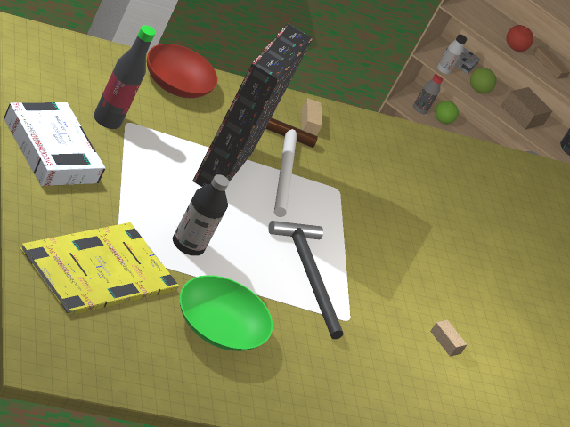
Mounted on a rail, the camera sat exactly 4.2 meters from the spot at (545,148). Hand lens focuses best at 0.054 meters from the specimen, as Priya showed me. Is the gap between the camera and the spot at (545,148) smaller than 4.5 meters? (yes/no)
yes
